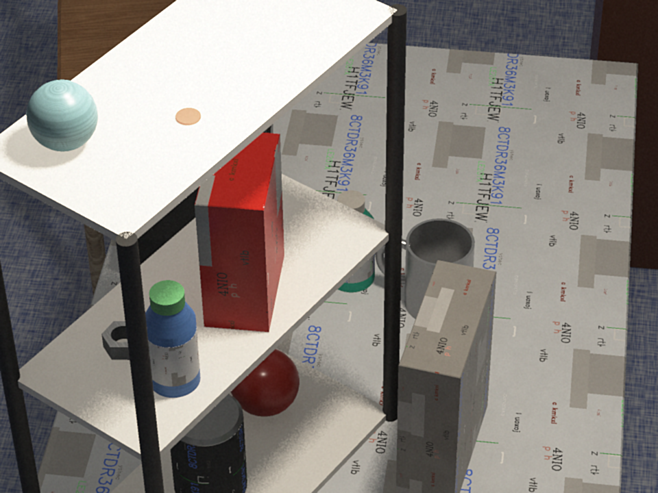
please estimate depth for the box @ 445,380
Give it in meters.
Approx. 1.9 m
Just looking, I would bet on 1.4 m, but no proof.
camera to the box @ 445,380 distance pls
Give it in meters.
Approx. 1.9 m
